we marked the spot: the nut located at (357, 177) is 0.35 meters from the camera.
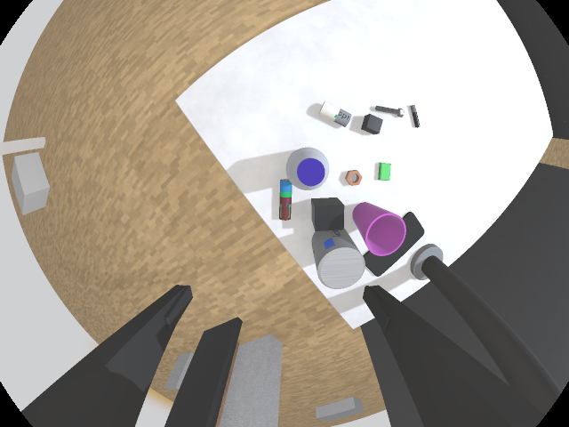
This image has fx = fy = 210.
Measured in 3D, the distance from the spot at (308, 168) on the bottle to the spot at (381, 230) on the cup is 0.2 meters.
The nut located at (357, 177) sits 0.35 meters from the camera.
